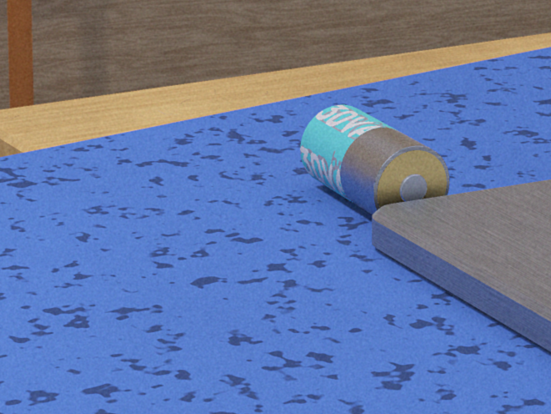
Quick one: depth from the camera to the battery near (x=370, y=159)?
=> Estimated at 0.671 meters.
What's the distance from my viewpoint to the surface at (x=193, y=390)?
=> Depth: 0.556 meters.
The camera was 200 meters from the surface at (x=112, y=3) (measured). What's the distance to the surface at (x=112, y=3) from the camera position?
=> That 200 meters doesn't fit this picture. I'd estimate 3.07 meters.
